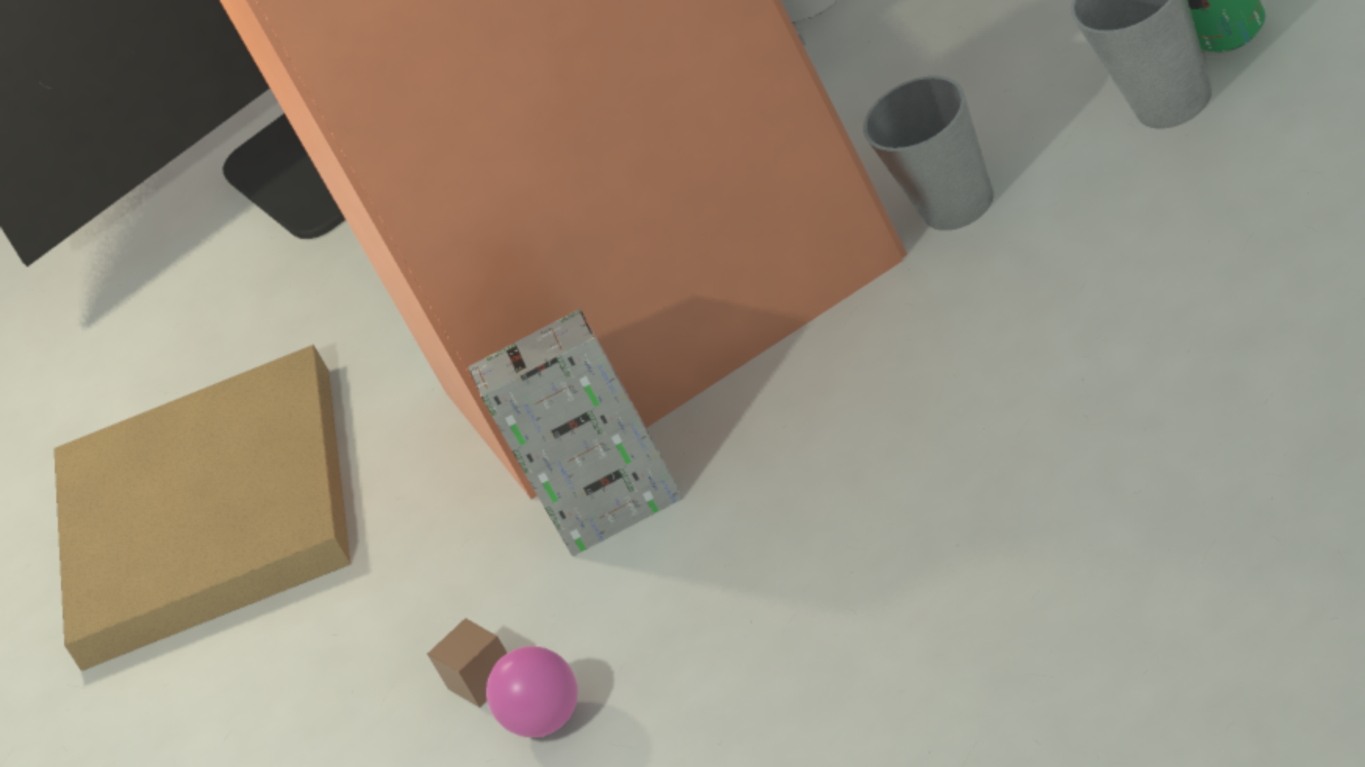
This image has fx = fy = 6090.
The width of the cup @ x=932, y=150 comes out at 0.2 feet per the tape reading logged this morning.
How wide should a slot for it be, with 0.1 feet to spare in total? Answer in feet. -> 0.3 feet.
